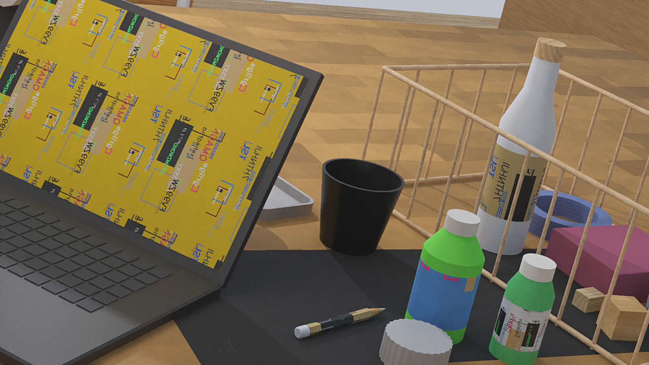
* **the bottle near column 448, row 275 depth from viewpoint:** 42.7 inches
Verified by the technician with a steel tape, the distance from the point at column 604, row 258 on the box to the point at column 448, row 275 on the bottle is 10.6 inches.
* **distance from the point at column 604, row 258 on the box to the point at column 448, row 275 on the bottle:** 10.6 inches
